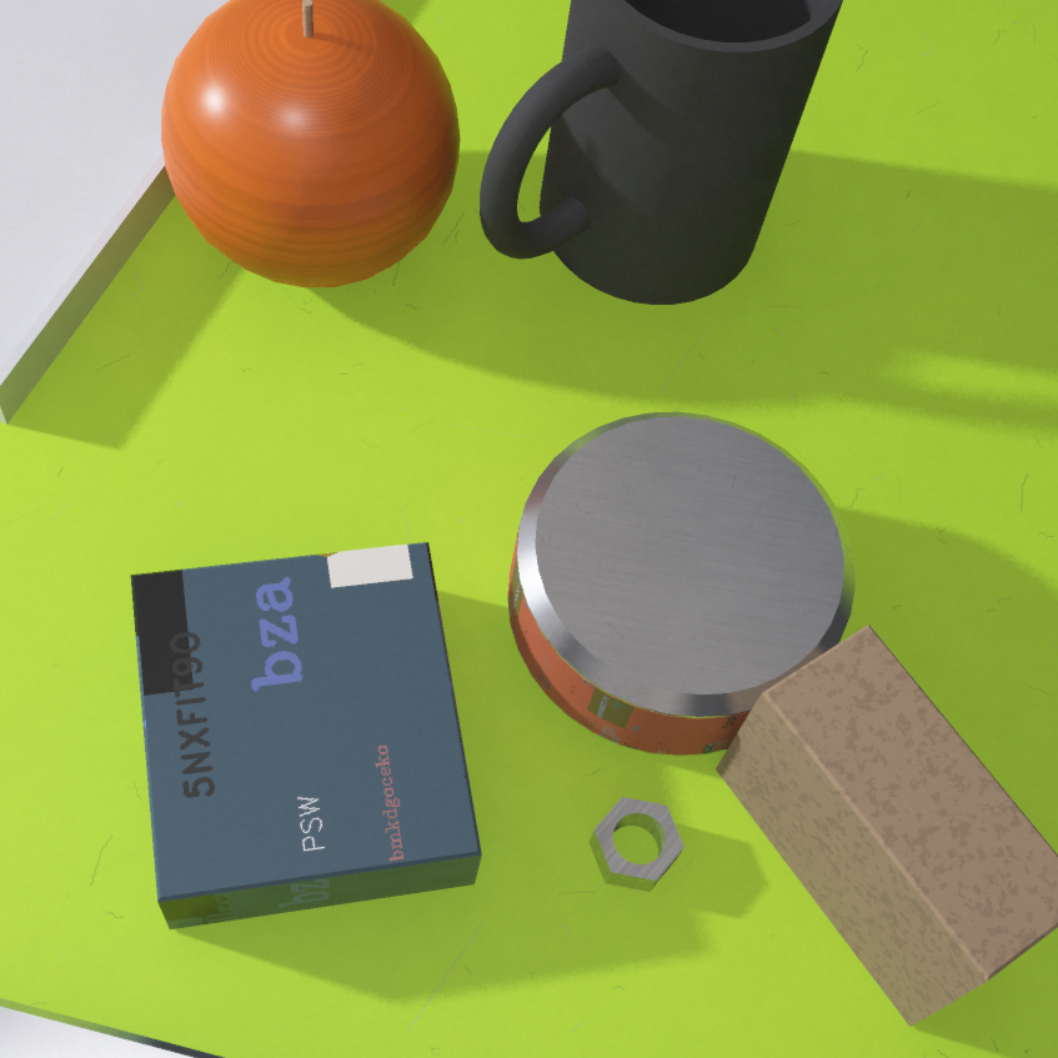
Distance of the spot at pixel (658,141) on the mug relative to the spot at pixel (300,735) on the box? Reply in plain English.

About 0.175 meters, straight-line.

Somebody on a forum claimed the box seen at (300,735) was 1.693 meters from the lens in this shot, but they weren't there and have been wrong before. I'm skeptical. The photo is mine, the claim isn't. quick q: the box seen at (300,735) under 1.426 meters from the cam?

Yep.

